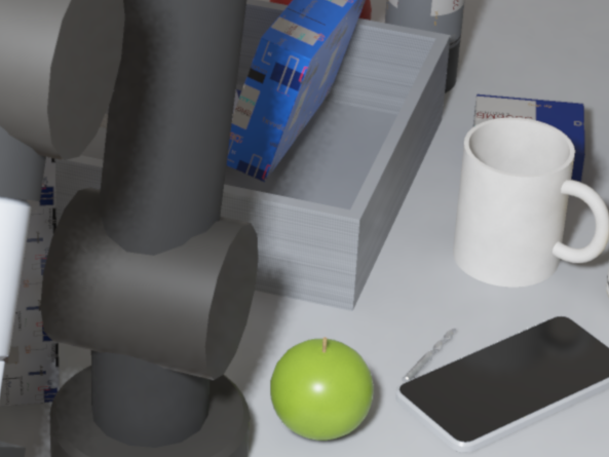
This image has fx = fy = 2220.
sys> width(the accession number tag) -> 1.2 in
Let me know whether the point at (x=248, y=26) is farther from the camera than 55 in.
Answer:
Yes
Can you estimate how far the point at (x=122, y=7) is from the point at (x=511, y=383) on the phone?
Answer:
About 19.1 in
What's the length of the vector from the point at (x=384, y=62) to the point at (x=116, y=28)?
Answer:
About 25.7 in
